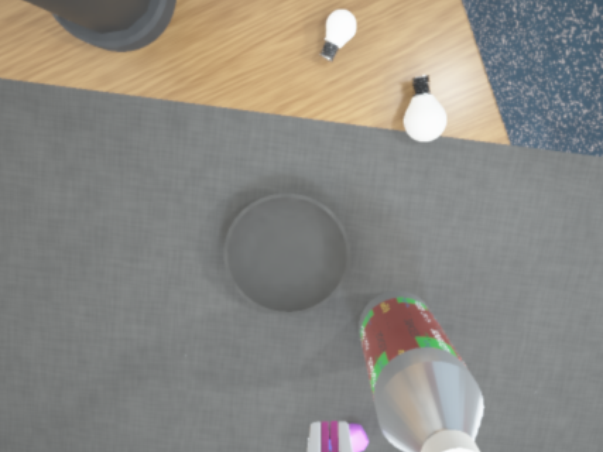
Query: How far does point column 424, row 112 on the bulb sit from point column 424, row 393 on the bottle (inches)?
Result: The distance is about 7.4in.
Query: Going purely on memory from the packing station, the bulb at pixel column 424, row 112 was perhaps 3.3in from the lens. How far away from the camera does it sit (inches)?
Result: I'd say 11.4in.
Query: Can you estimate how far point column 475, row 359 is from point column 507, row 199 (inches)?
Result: Close to 5.7in.
